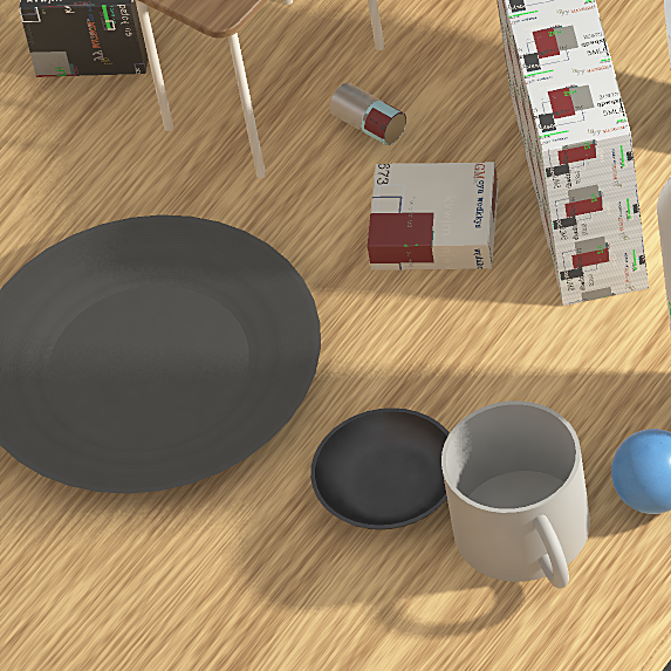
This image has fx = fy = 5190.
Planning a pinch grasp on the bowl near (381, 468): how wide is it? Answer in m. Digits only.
0.09
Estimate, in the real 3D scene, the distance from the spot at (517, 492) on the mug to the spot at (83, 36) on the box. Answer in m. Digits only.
0.5
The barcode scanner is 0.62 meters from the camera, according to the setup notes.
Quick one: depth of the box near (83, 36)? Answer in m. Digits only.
3.7
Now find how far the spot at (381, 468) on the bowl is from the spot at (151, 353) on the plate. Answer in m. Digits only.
0.19
